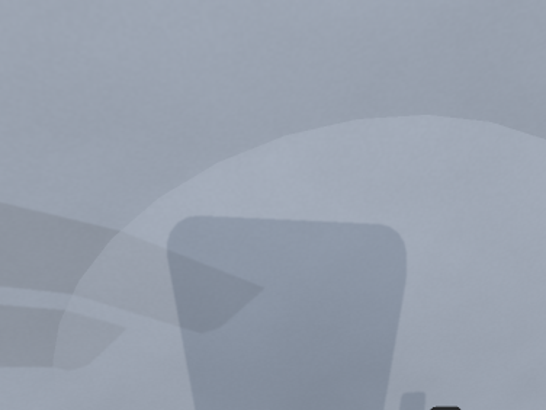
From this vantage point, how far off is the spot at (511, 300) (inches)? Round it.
5
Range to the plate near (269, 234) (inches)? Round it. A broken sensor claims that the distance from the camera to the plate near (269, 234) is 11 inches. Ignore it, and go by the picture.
4
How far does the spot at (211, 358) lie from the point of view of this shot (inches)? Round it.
4
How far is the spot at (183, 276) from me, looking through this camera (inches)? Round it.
4
